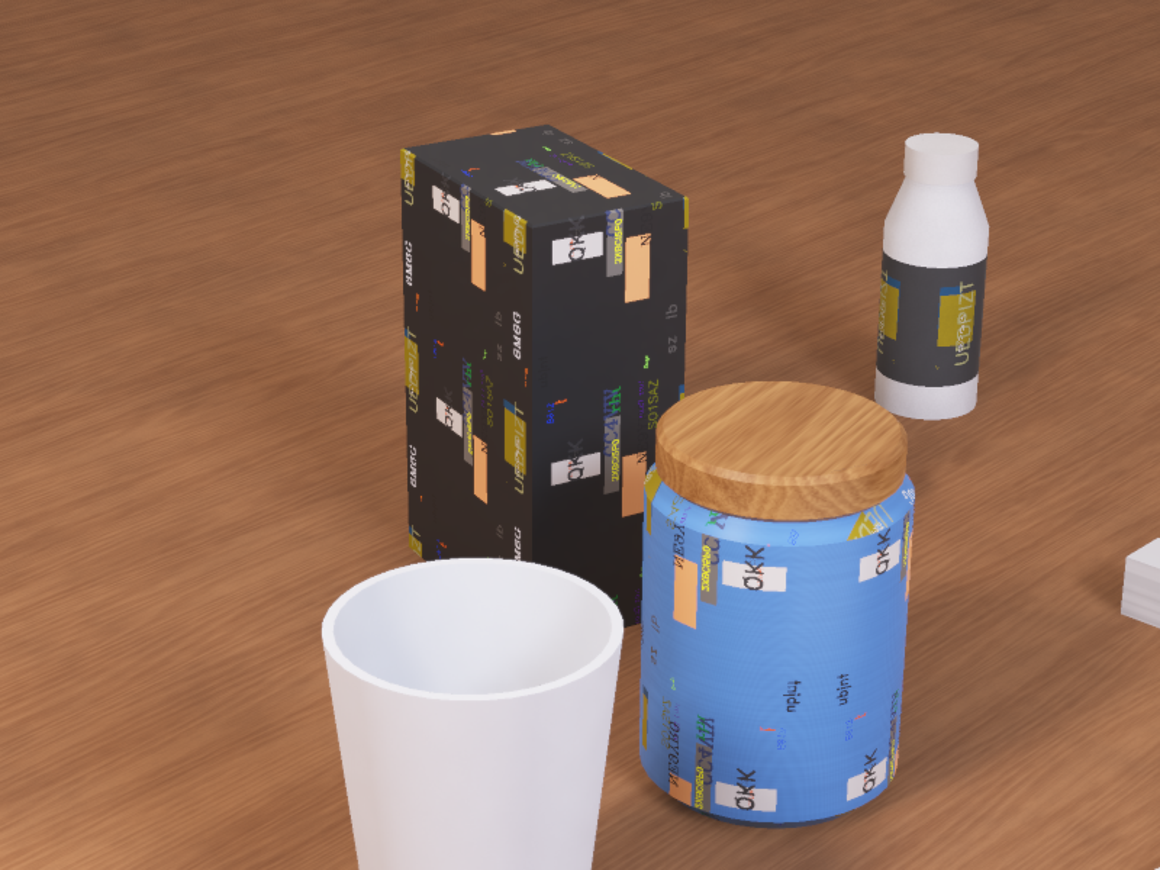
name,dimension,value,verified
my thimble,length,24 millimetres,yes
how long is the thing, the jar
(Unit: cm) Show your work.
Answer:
Distance from the camera ≈ 81.0 cm
Opposite edges: (771, 827), (782, 382)
Size in pixels = √((782 - 771)² + (827 - 382)²) = 445 px
Focal length ≈ 2600 px
Real size = distance from the camera · size in pixels / focal length = 81.0 · 445 / 2600 = 13.9 cm
